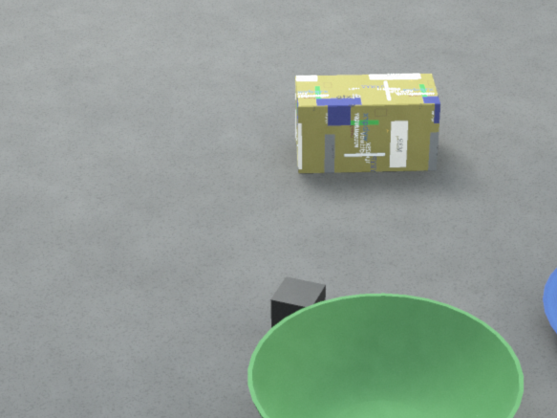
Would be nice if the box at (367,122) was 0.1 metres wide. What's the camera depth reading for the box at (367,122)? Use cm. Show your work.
Actual size ≈ 9.1 cm
Opposite edges: (367, 74), (368, 171)
Size in pixels = √((368 − 367)² + (171 − 74)²) = 97 px
Focal length ≈ 1260 px
Distance = focal length × actual size ÷ size in pixels = 1260 × 9.1 ÷ 97 = 118.2 cm
